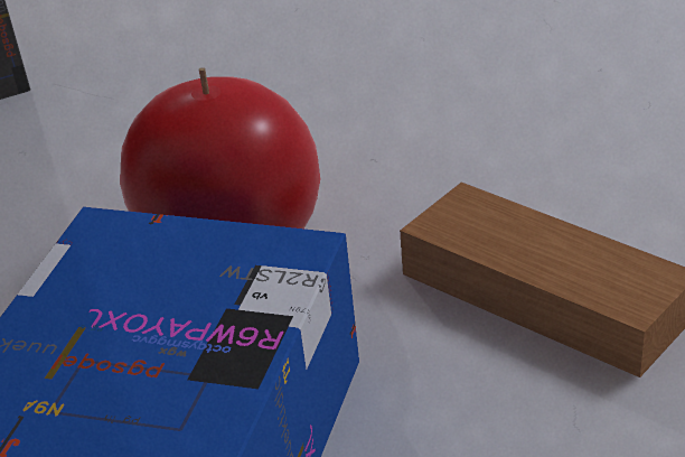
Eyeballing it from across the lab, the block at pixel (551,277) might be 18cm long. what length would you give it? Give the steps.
Depth: about 48.6 cm
Edges: (408, 225), (683, 330)
Span in pixels = sqrt((683 - 408)^2 + (330 - 225)^2) = 294 px
Focal length: about 1240 px
Real span = depth * span in pixels / focal length = 48.6 * 294 / 1240 = 11.5 cm
